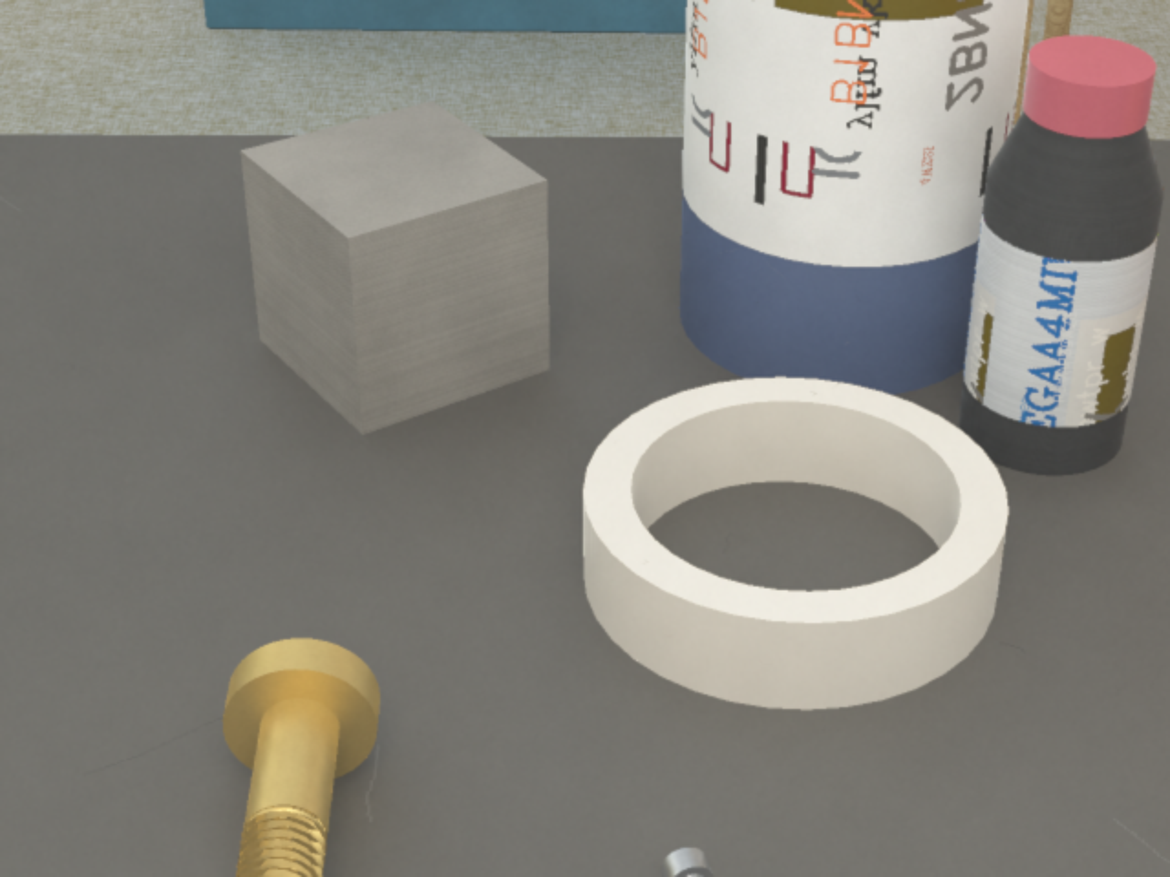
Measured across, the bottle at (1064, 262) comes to 4.3 centimetres.
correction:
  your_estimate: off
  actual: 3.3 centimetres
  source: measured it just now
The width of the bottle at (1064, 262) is 3.3 centimetres.
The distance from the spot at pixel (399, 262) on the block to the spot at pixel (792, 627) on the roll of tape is 11.5 centimetres.
